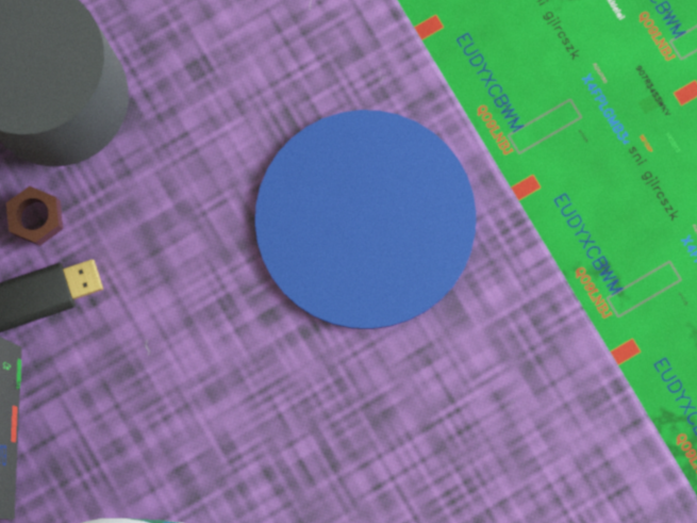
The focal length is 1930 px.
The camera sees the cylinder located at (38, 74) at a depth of 69.6 cm.
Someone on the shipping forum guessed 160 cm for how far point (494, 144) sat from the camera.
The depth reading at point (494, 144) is 161.4 cm.
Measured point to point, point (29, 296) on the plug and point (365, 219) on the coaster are 13.2 cm apart.
